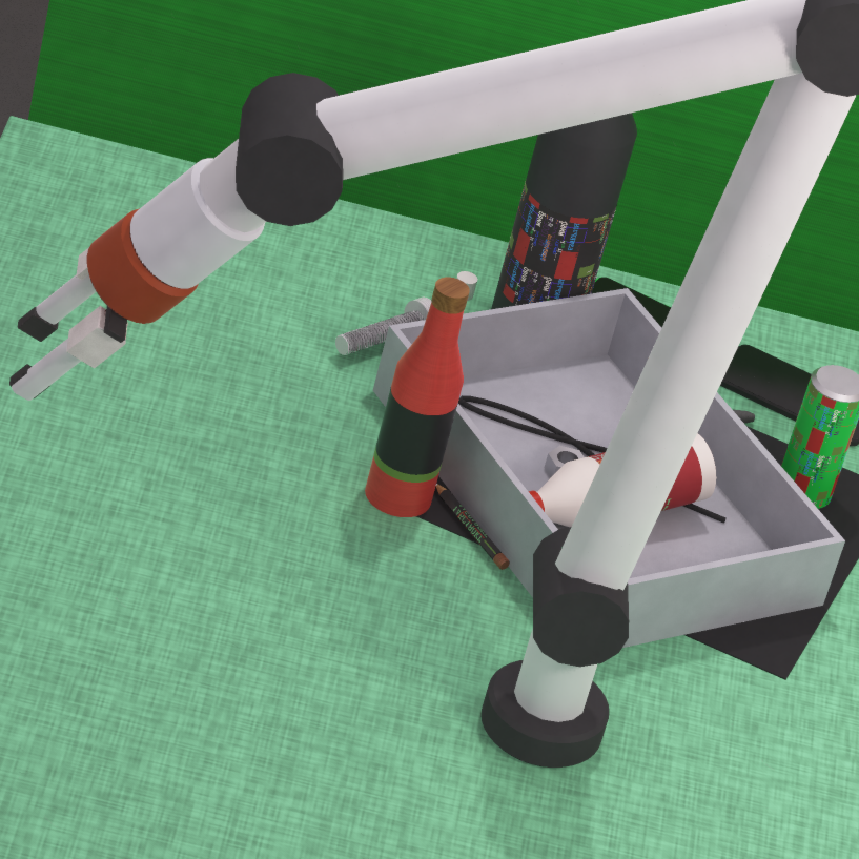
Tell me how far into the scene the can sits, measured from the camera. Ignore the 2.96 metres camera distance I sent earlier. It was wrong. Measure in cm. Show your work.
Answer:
Real span ≈ 5.1 cm
Opposite edges: (795, 425), (848, 443)
Apparent span = √((848 − 795)² + (443 − 425)²) = 56 px
Focal length ≈ 4000 px
Depth = focal length × real span ÷ apparent span = 4000 × 5.1 ÷ 56 = 364.3 cm
